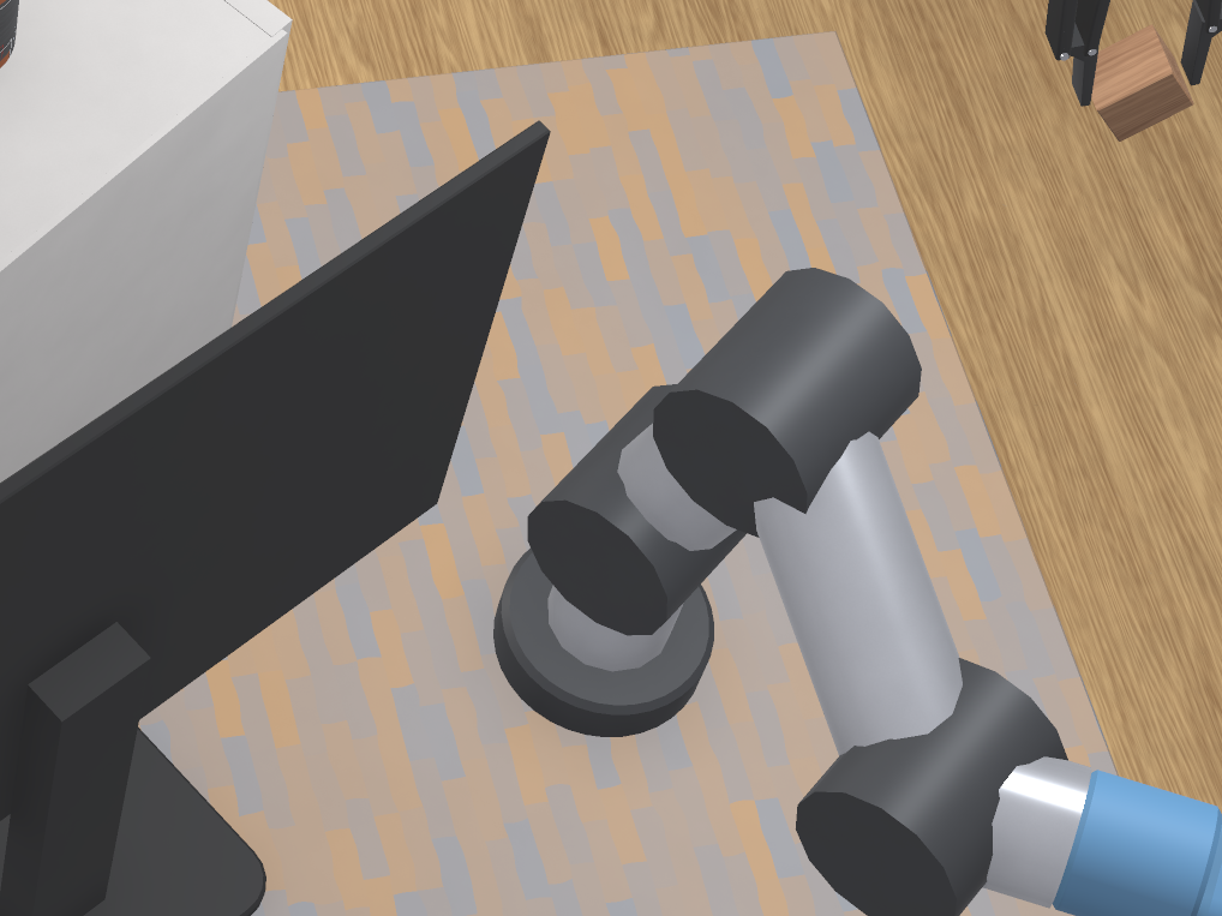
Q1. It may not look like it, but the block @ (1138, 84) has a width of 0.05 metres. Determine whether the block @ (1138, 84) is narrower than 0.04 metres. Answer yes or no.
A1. no

